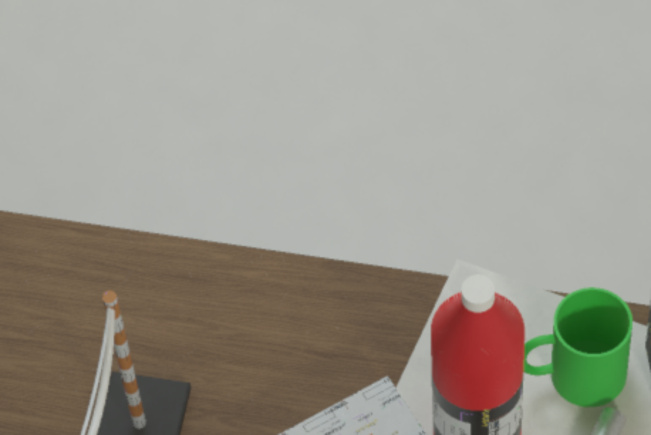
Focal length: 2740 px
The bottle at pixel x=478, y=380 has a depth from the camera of 252 cm.
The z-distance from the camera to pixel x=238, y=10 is 376 cm.
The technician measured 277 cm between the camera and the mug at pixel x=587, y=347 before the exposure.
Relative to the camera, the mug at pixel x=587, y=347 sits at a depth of 277 cm.
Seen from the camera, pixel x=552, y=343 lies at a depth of 268 cm.
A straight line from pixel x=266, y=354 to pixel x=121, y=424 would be 17 cm long.
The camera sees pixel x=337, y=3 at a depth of 375 cm.
